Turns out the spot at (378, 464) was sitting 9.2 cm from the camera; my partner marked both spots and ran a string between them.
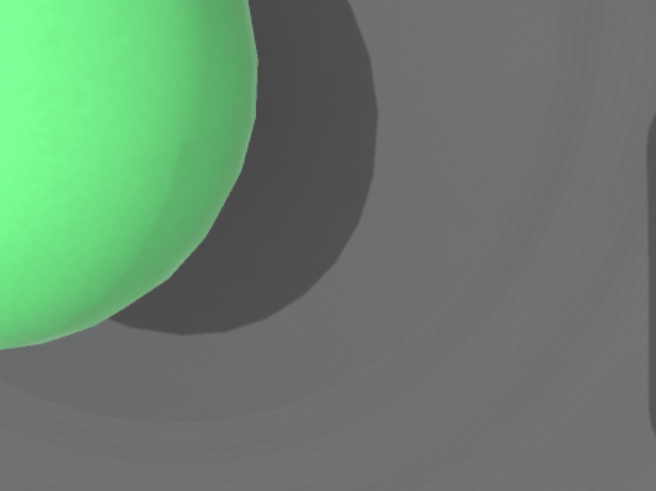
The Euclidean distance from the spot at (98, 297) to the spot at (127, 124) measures 1.3 cm.
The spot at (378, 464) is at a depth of 9.2 cm.
